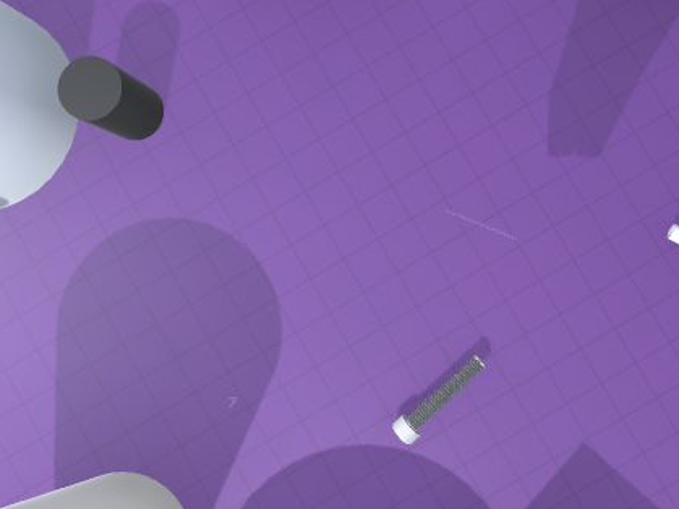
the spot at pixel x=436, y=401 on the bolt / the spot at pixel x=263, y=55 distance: 0.14 m
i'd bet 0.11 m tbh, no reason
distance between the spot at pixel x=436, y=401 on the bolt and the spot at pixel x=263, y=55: 0.14 m
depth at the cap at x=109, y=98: 0.2 m
